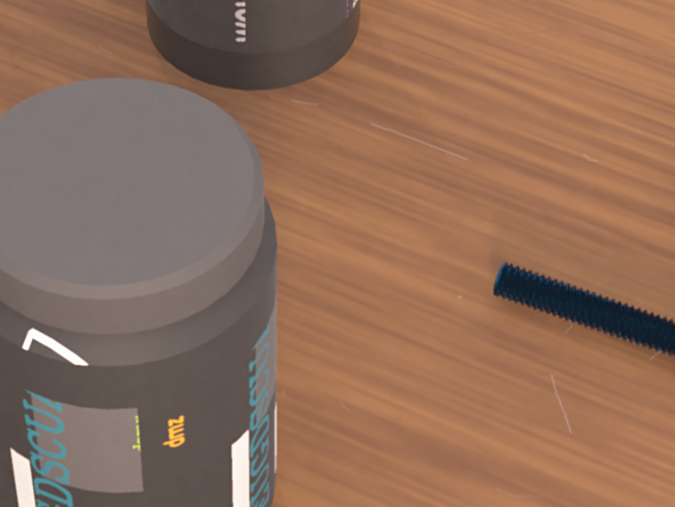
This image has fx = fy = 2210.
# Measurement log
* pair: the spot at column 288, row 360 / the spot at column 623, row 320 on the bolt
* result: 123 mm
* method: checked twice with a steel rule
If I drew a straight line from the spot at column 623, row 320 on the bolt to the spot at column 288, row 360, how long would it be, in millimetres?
123 mm.
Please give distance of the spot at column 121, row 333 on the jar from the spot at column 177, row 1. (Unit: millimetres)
Approx. 276 mm.
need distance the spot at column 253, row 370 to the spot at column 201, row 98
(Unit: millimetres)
Approx. 85 mm.
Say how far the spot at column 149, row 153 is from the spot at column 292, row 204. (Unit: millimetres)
Approx. 207 mm.
